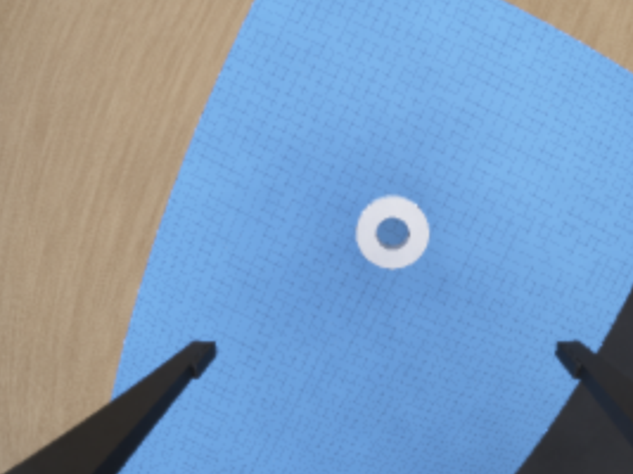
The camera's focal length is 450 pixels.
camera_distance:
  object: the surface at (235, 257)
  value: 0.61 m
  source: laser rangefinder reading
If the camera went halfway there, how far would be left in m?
0.305
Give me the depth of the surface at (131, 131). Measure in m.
1.752
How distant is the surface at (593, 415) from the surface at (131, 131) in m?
1.866
